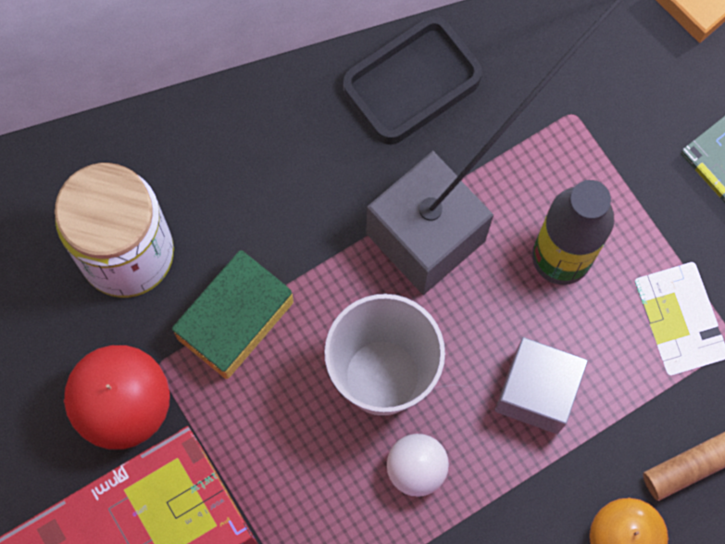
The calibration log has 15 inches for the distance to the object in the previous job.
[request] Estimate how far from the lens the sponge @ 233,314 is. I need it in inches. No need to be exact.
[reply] Maybe 48 inches.
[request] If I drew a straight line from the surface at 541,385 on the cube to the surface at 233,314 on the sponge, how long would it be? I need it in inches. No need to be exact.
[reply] About 10 inches apart.
